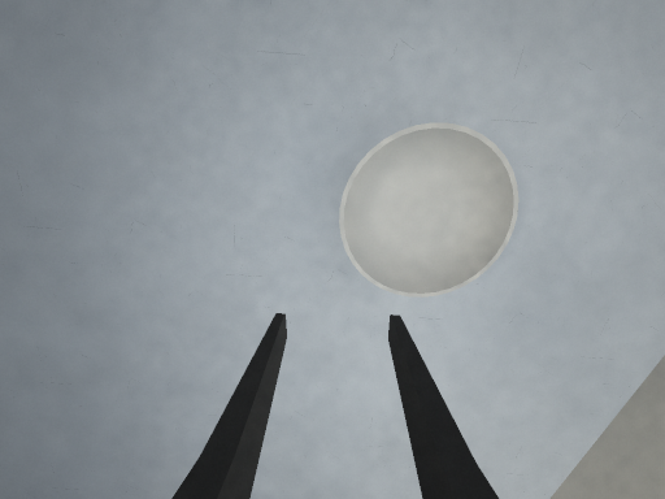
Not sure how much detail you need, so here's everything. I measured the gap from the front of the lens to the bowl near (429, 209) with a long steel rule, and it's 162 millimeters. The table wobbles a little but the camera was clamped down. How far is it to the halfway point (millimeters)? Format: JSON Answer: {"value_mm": 81}
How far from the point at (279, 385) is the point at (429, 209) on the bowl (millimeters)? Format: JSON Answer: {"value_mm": 162}
